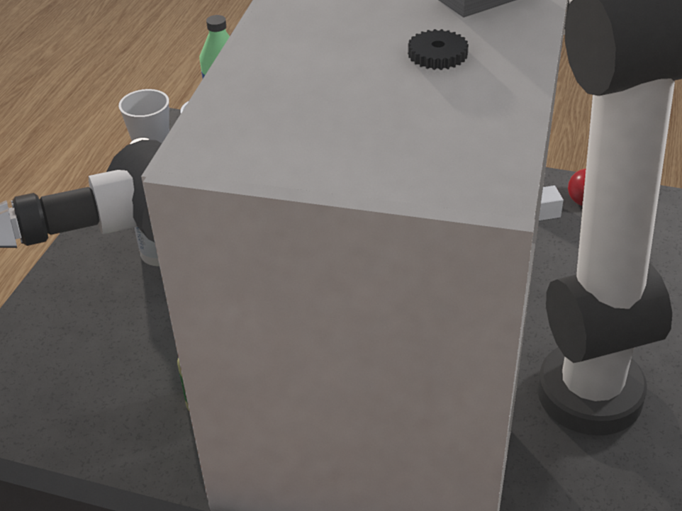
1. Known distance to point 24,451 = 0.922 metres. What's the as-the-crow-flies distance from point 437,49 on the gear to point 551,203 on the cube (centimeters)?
Straight line: 64 centimetres.
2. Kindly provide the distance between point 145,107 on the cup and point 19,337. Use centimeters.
Straight line: 36.5 centimetres.
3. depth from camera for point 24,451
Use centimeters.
It's 92.2 centimetres, as stated.
